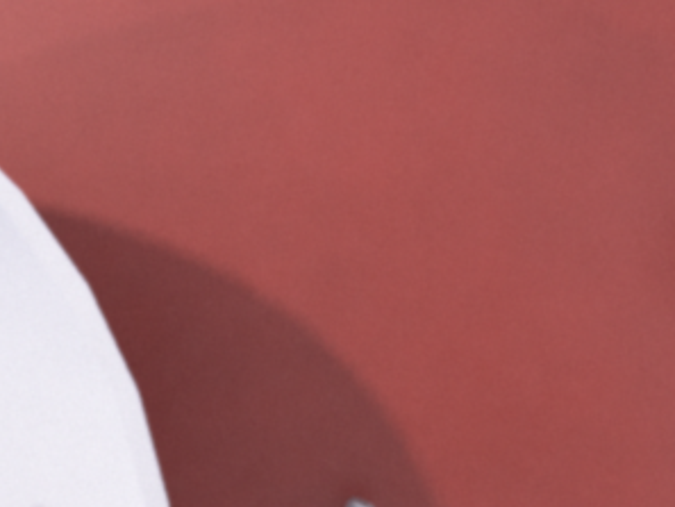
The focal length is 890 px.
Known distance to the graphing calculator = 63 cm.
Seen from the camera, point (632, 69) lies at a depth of 18.1 cm.
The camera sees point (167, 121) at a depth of 17.4 cm.
